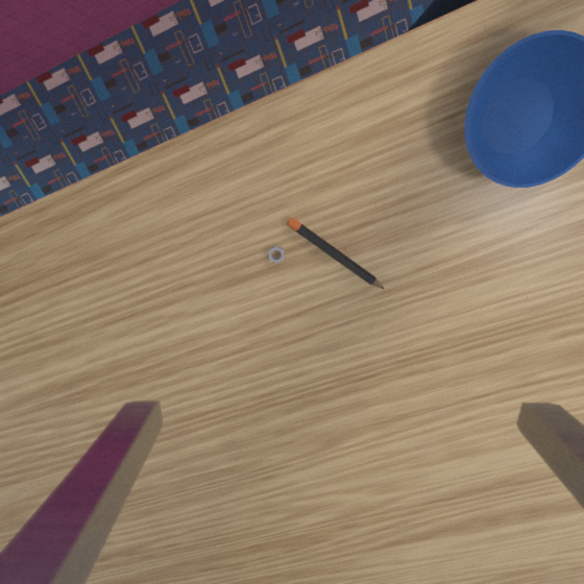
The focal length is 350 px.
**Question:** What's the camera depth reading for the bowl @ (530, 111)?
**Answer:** 12.8in

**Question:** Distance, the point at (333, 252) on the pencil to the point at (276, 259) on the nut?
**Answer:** 2.4in

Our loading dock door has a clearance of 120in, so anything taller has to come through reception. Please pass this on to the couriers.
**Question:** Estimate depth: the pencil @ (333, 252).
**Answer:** 14.8in

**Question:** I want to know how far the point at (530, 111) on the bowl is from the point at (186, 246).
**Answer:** 14.2in

